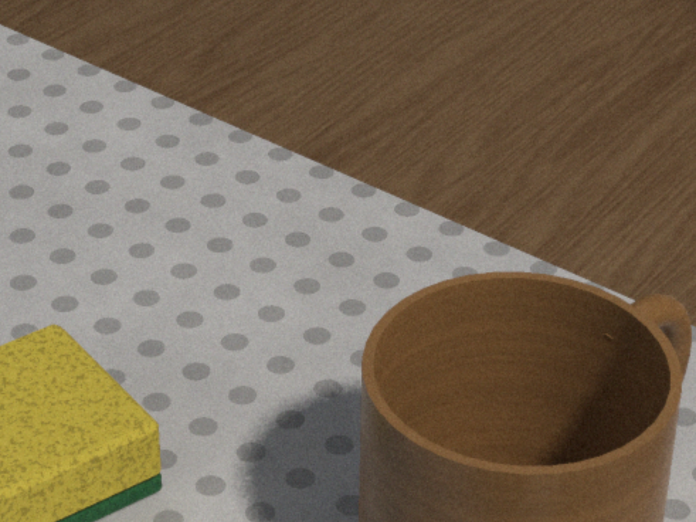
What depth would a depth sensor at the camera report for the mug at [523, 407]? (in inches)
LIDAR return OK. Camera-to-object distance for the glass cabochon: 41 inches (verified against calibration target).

24.1

